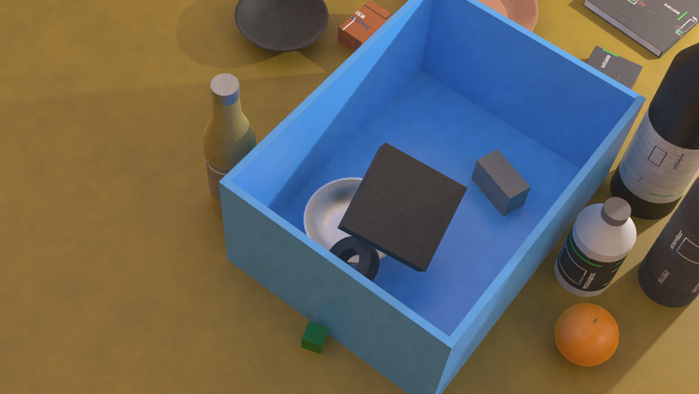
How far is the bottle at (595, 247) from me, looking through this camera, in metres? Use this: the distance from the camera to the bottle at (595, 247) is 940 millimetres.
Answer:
0.94 metres
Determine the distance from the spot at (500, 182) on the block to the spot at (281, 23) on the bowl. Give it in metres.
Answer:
About 0.356 metres
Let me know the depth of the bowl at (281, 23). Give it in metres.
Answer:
About 1.195 metres
